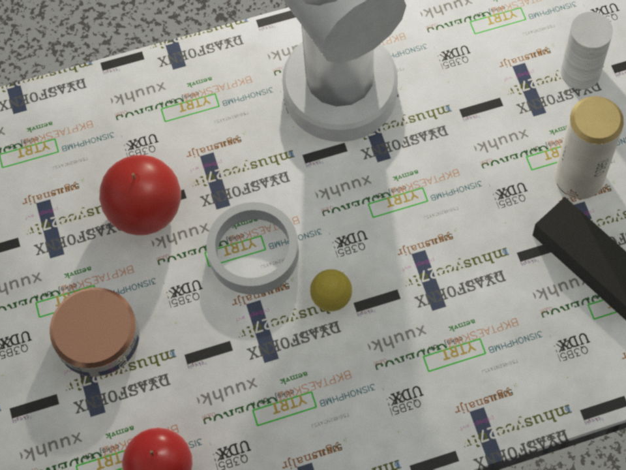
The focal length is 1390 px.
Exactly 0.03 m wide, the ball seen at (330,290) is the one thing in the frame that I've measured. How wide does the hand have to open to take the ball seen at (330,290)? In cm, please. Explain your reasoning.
Real size = 3.0 cm (your figure)
So the width is 3.0 cm.
